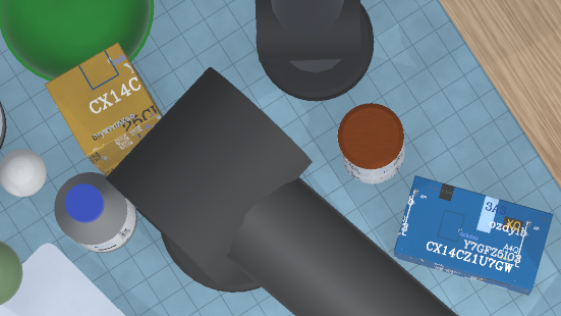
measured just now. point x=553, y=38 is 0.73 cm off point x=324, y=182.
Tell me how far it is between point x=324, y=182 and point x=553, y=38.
I think there's been a mix-up: it looks like 0.73 meters, not 0.73 cm.
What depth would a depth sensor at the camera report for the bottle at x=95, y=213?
2.53 meters
